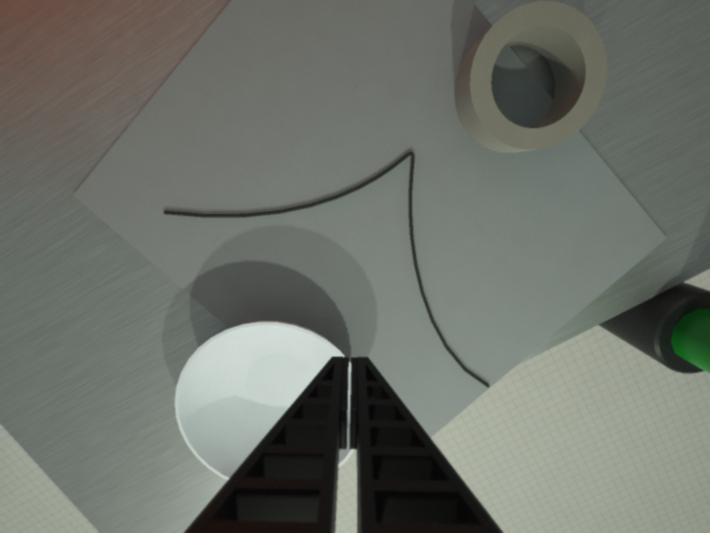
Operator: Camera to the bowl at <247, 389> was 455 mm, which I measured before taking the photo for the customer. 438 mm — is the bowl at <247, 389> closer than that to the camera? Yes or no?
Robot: no
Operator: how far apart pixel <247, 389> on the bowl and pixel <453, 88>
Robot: 400 mm
